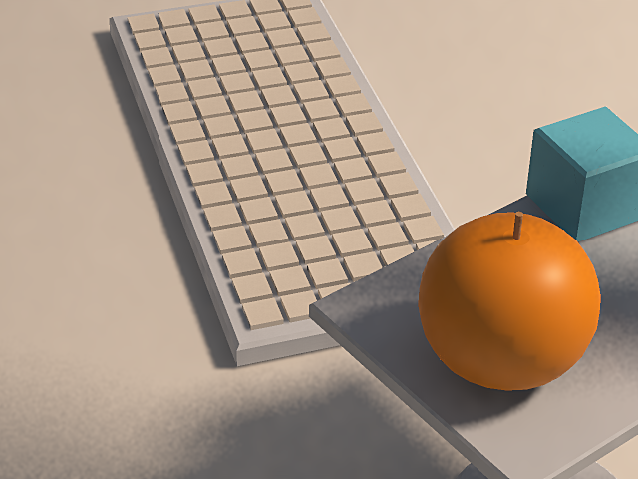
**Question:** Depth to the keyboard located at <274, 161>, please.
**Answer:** 33.3 inches

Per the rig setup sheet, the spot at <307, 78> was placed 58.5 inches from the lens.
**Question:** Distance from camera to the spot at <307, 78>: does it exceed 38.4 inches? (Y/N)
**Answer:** Y

